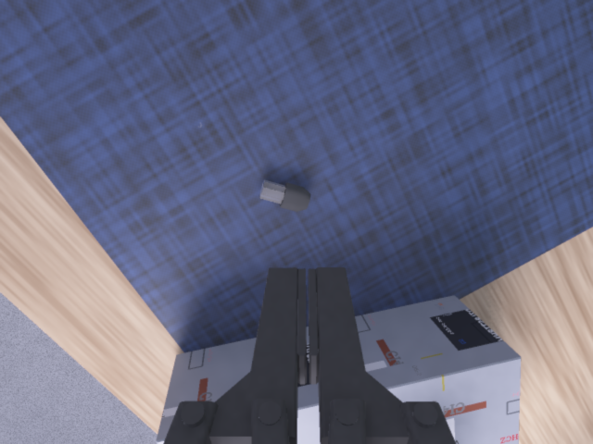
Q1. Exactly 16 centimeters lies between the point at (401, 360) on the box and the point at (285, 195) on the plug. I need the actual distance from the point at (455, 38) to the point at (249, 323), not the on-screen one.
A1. ~30.1 centimeters

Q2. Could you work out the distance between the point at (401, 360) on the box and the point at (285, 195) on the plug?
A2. 16 centimeters

